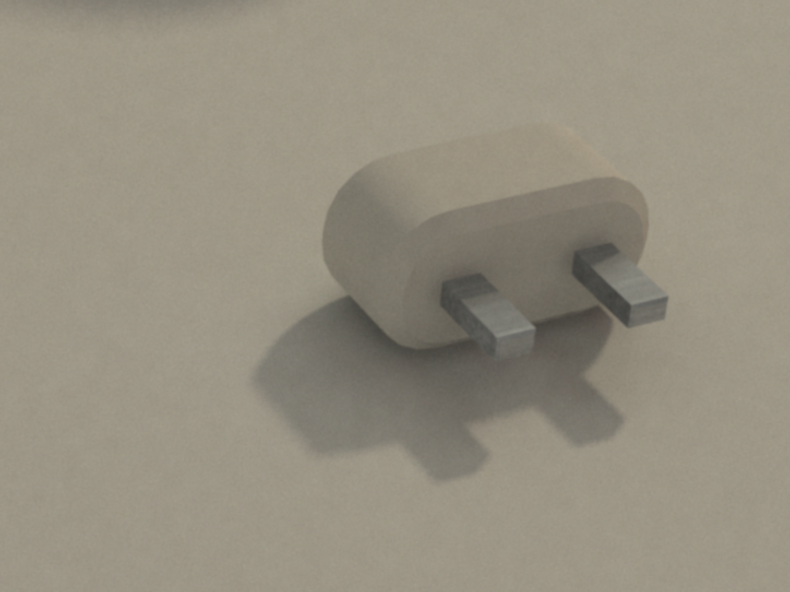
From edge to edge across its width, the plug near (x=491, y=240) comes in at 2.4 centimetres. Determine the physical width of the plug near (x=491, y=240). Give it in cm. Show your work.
True size ~ 2.4 cm (as stated)
No estimate is needed, so the answer is 2.4 cm.
